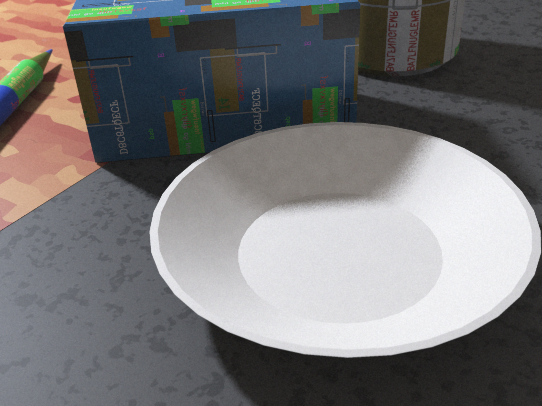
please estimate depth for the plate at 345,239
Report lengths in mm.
258 mm.
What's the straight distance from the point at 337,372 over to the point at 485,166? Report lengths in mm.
112 mm.
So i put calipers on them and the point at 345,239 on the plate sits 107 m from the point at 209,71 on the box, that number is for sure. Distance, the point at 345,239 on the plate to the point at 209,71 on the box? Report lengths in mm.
I think there's been a mix-up: it looks like 107 mm, not 107 m.
